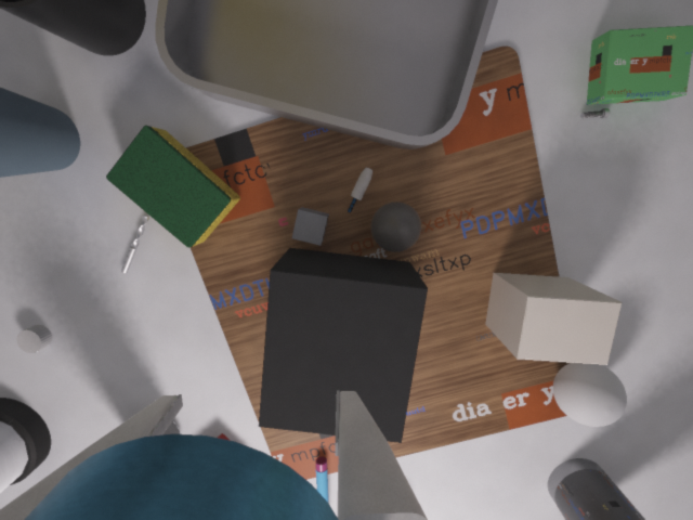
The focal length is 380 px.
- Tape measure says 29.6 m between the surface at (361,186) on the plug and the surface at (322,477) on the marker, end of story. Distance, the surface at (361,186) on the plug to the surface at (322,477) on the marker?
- About 29.6 cm, going by the photo. Is 29.6 m a typo?
